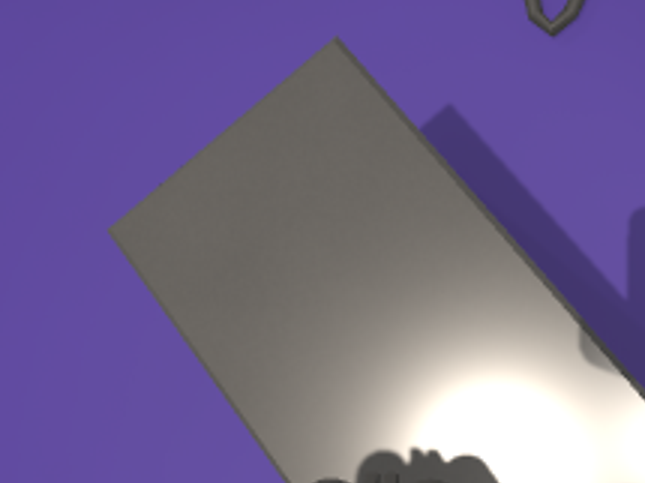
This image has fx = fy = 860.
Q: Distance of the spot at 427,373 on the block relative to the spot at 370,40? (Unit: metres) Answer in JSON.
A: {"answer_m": 0.111}
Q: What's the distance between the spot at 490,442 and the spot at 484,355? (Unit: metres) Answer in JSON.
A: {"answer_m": 0.012}
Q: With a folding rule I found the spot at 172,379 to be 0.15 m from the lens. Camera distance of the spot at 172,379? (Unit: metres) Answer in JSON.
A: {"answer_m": 0.15}
